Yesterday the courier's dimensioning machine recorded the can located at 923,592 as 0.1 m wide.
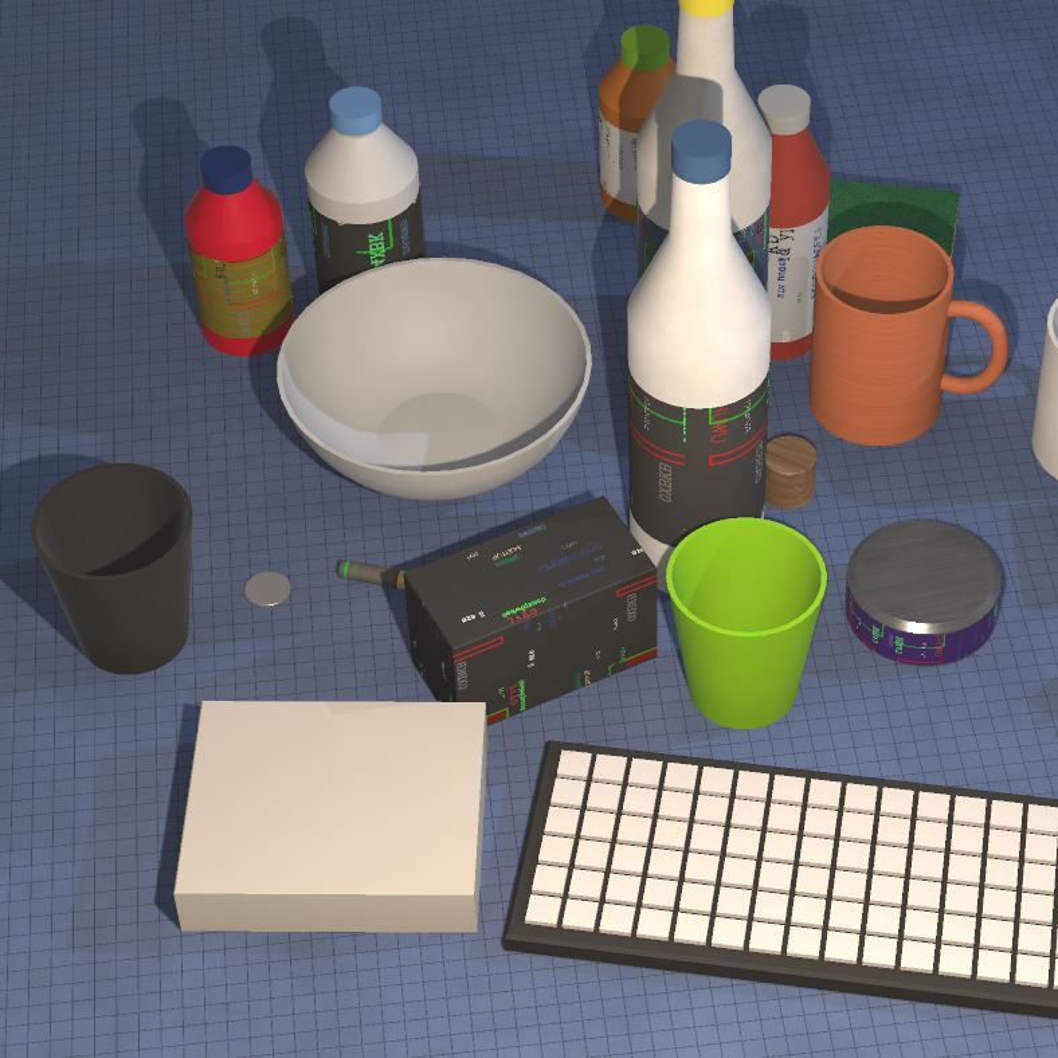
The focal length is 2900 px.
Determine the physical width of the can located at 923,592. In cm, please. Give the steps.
Physical span = 10.0 cm, as given
Answer: 10.0 cm
